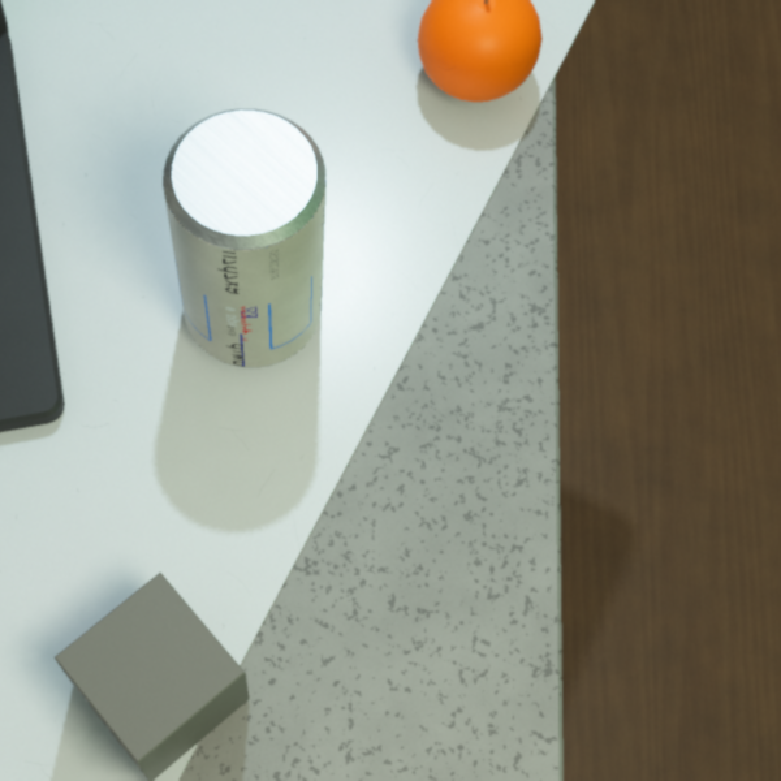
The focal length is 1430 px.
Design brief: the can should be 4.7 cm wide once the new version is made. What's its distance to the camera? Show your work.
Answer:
Physical span ≈ 6.2 cm
Endpoints: (172, 238), (323, 238)
Span in pixels = 323 - 172 = 151 px
Distance = focal length * physical span / span in pixels = 1430 * 6.2 / 151 = 58.7 cm
